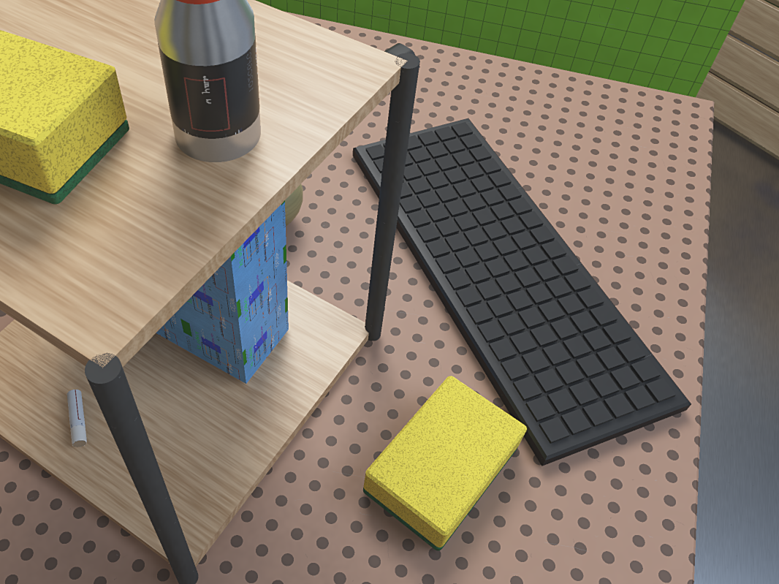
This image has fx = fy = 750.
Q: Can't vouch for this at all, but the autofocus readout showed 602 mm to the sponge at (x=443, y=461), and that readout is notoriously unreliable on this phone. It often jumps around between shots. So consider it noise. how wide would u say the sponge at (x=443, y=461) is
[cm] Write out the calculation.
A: Depth: about 52.3 cm
Endpoints: (402, 428), (484, 491)
Span in pixels = sqrt((484 - 402)^2 + (491 - 428)^2) = 103 px
True span = depth * span in pixels / focal length = 52.3 * 103 / 750 = 7.2 cm
